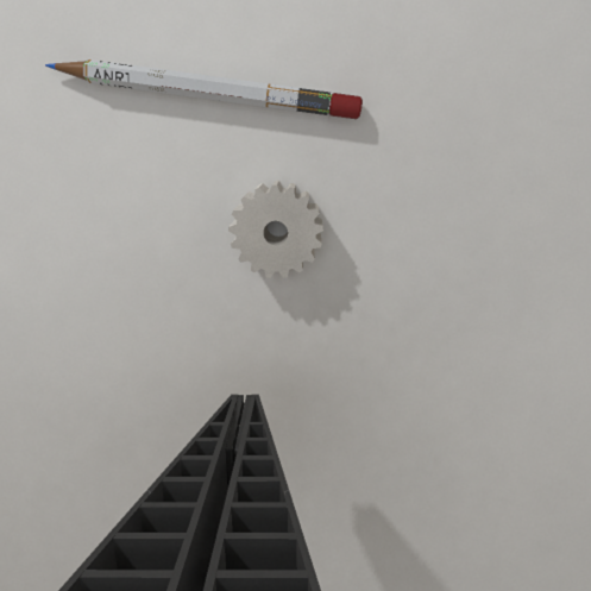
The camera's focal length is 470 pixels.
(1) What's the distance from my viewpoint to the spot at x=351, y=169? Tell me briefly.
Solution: The depth of the spot at x=351, y=169 is 19.4 cm.
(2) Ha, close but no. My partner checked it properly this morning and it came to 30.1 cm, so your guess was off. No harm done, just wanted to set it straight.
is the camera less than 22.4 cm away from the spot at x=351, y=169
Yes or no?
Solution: No
